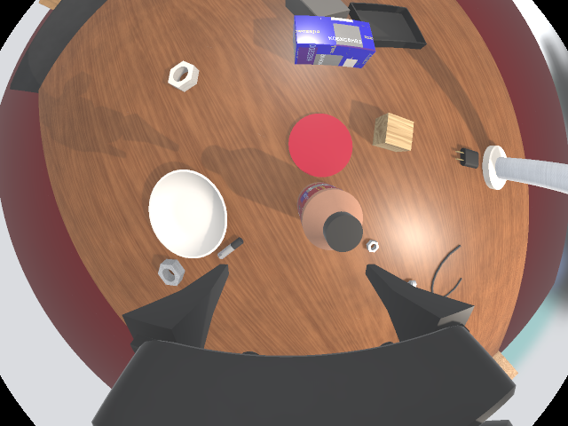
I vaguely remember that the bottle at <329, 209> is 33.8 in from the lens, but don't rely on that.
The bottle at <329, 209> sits 6.6 in from the camera.
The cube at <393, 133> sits 8.3 in from the camera.
